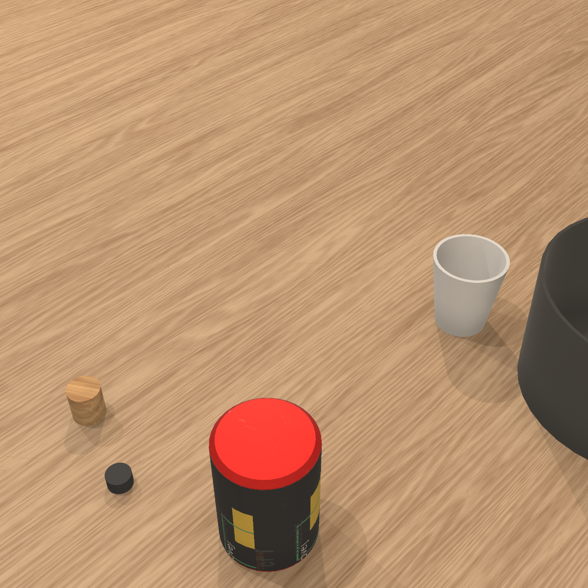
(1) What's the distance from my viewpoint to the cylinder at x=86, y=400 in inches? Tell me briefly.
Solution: The cylinder at x=86, y=400 sits about 25.7 inches away.
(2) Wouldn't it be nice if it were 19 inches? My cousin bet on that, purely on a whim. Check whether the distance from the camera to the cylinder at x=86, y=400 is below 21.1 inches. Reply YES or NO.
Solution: NO.
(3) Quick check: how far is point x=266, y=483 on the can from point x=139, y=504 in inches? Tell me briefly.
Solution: Around 6.2 inches, point to point.
